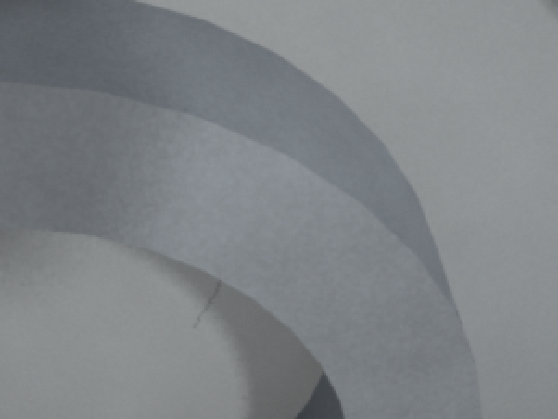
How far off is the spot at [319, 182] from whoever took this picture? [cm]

8.4 cm

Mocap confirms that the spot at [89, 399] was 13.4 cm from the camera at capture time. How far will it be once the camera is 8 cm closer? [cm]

5.4 cm

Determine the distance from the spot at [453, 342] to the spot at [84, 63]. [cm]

5.1 cm

